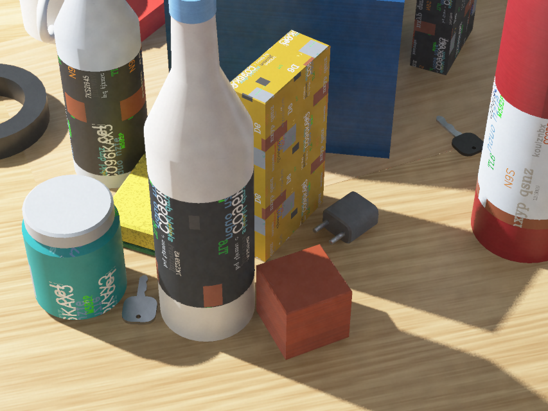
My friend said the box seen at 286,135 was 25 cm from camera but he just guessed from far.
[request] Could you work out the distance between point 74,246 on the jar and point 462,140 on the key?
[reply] roughly 40 cm
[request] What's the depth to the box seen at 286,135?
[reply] roughly 92 cm
